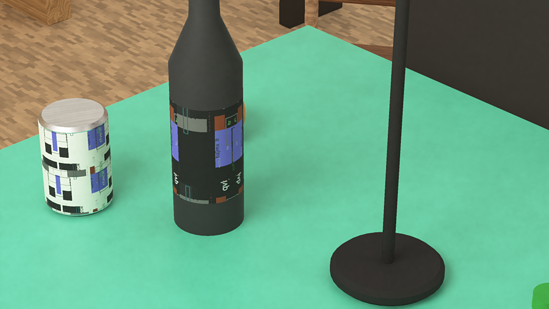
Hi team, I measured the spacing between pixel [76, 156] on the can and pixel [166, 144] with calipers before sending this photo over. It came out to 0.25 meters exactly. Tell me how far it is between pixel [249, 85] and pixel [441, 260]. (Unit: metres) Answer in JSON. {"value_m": 0.59}
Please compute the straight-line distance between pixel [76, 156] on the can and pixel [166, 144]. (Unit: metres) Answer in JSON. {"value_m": 0.25}
